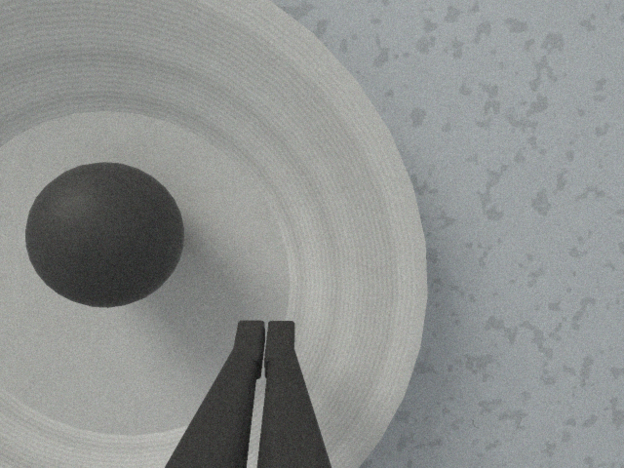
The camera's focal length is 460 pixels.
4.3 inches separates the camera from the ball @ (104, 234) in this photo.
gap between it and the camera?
4.3 inches
